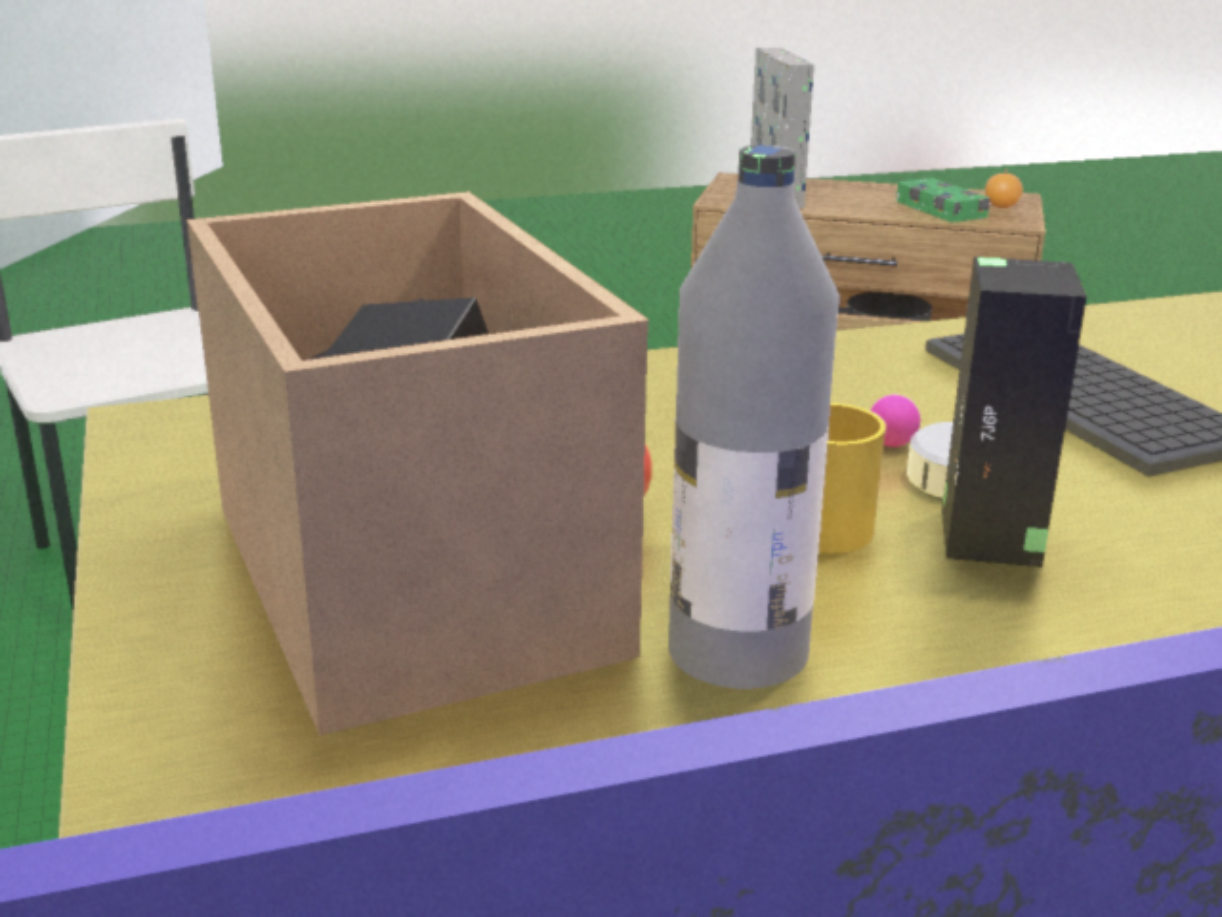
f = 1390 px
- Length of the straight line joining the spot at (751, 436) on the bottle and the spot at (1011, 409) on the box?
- 249 millimeters.
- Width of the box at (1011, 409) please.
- 73 millimeters.
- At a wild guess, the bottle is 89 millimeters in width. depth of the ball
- 1120 millimeters.
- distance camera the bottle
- 760 millimeters.
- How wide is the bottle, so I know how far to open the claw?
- 85 millimeters.
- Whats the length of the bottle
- 316 millimeters.
